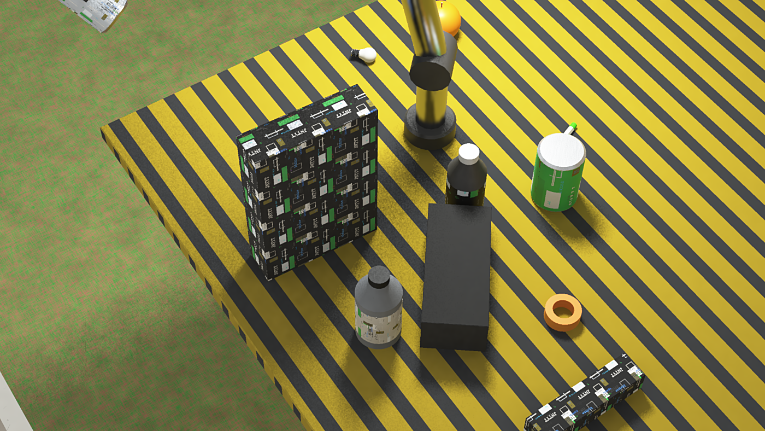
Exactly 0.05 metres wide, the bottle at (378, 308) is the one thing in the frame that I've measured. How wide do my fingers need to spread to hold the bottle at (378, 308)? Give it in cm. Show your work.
Physical size: about 5.0 cm (from the question)
So the width is 5.0 cm.
